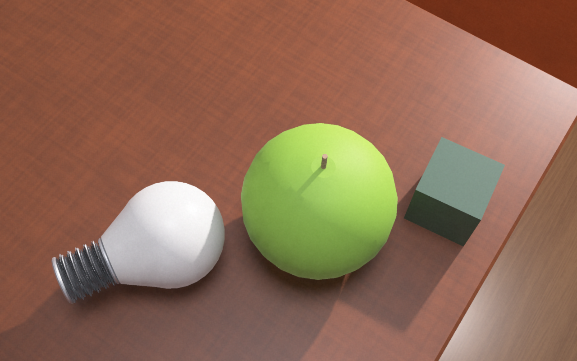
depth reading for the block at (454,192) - 0.357 meters.
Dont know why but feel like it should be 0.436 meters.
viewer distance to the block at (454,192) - 0.357 meters.
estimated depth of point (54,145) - 0.407 meters.
